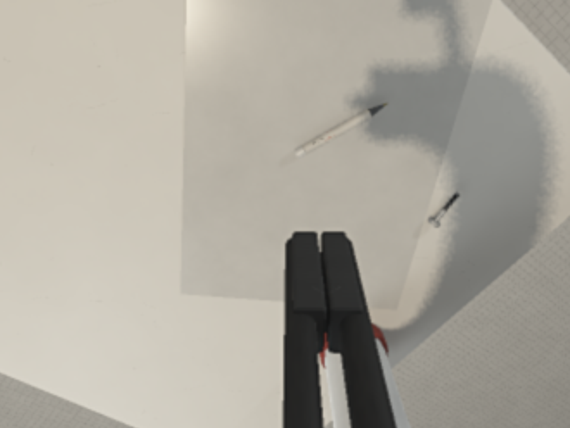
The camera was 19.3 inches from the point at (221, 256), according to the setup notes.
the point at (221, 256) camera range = 19.3 inches
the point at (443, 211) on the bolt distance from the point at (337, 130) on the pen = 6.2 inches
